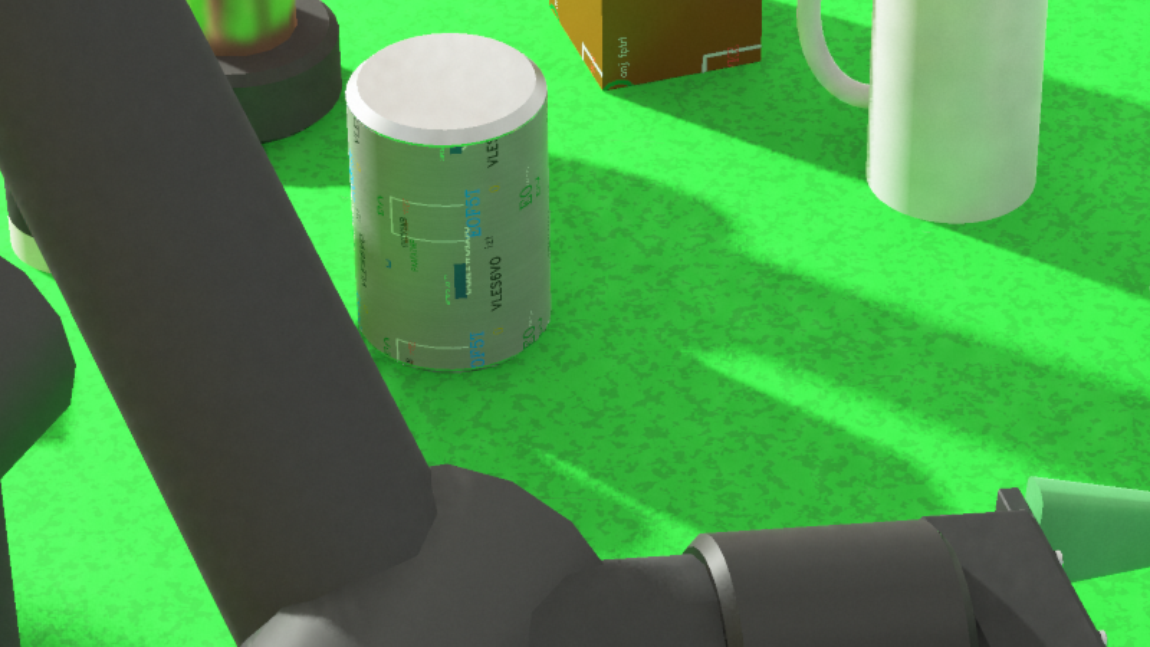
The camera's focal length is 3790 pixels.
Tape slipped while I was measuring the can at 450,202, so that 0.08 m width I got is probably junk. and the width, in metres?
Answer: 0.07 m
